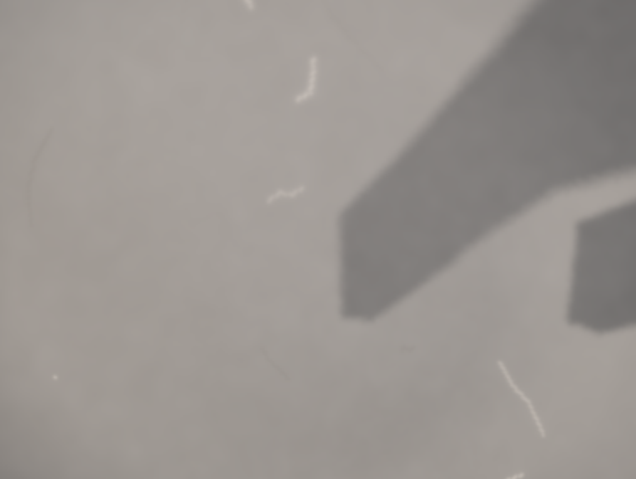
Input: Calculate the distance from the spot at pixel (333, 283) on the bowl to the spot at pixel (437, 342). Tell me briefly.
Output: roughly 16mm
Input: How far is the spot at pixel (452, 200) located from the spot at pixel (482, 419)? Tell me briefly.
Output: Close to 32mm.
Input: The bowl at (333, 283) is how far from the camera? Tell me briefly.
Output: 109mm from the camera.
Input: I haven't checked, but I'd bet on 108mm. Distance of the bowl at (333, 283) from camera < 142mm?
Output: Yes.
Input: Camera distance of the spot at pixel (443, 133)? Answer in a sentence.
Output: It's roughly 100mm from the lens.
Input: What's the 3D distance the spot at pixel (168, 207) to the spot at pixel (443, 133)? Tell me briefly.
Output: Close to 32mm.
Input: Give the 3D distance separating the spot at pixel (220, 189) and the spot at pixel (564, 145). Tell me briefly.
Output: Approximately 38mm.
